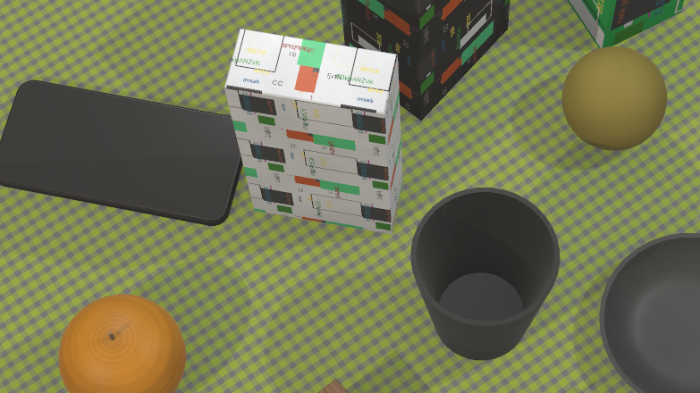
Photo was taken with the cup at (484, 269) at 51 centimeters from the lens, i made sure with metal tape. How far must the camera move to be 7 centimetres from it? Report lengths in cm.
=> 44 centimetres
